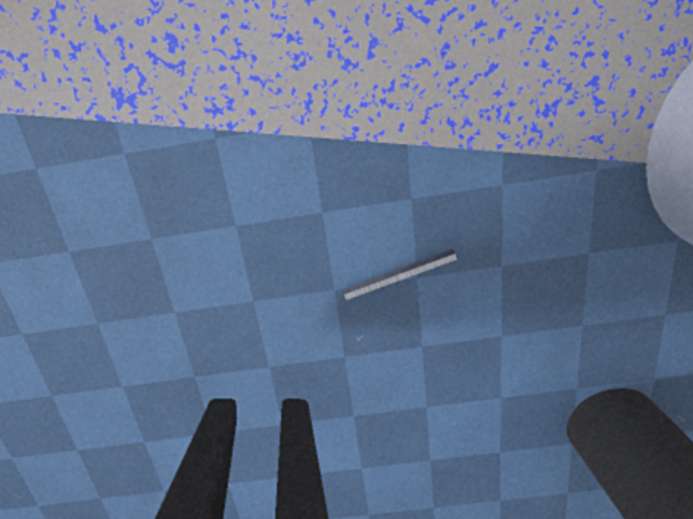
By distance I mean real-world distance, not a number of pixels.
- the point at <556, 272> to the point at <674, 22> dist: 0.073 meters.
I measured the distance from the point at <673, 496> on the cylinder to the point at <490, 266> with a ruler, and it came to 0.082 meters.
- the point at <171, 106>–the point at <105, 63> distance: 0.02 meters.
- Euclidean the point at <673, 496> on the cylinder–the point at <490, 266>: 0.082 meters.
